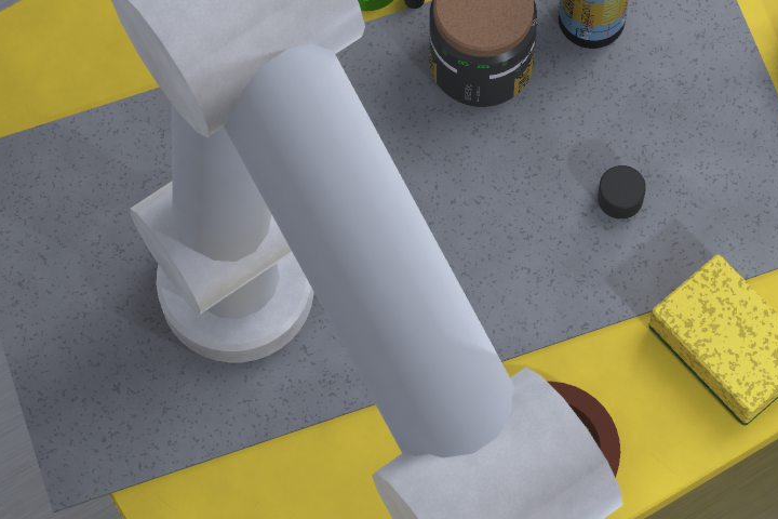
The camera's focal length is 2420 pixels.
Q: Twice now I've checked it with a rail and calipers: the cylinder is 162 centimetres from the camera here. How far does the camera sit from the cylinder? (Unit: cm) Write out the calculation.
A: Distance from the camera ≈ 162.0 cm (as stated)
So the depth is 162.0 cm.
